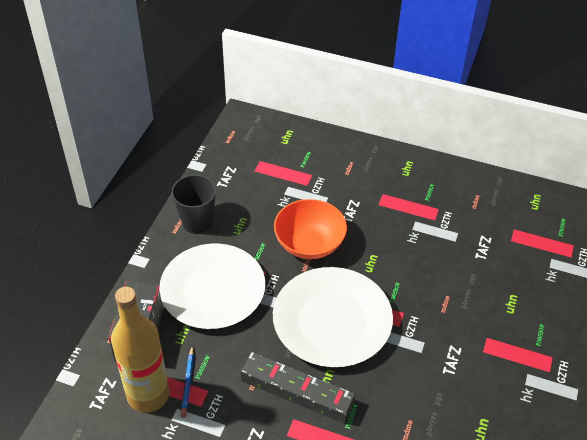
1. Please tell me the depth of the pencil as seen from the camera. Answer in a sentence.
Its depth is about 1.53 meters.
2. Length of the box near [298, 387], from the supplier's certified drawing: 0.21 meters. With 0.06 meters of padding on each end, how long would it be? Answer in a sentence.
It works out to 0.33 meters.
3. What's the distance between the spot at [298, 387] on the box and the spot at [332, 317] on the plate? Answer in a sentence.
It comes to 0.19 meters.
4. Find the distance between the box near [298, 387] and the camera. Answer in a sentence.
It's 1.54 meters away.
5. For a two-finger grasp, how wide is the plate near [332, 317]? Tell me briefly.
0.23 meters wide.
